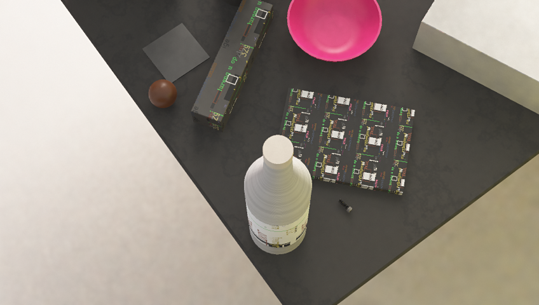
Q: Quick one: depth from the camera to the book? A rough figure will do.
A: 107 centimetres
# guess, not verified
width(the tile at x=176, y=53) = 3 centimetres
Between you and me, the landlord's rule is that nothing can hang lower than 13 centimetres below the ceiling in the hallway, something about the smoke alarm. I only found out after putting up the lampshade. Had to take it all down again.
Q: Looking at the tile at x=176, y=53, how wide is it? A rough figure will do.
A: 7 centimetres
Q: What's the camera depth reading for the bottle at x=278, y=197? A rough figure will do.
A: 83 centimetres
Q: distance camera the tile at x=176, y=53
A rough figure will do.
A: 113 centimetres
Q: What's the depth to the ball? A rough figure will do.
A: 107 centimetres
